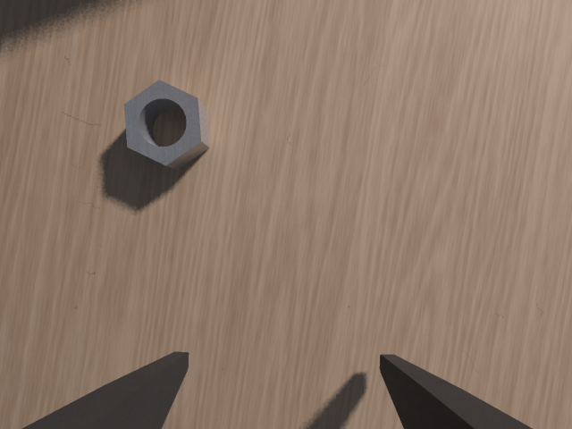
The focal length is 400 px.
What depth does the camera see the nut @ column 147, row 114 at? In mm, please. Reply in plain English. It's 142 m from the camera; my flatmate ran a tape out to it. It looks closer to 142 millimetres, so I'd double-check that 142 m.
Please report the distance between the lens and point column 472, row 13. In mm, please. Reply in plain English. Its depth is about 147 millimetres.
